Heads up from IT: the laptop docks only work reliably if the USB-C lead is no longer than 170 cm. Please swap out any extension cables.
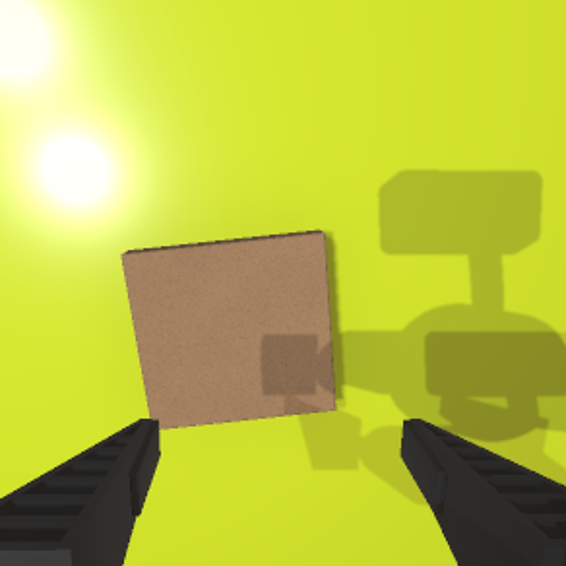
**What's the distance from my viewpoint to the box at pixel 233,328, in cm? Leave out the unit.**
26

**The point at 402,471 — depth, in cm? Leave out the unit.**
31

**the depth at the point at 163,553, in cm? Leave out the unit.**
30

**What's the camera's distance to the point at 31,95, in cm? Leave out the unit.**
26

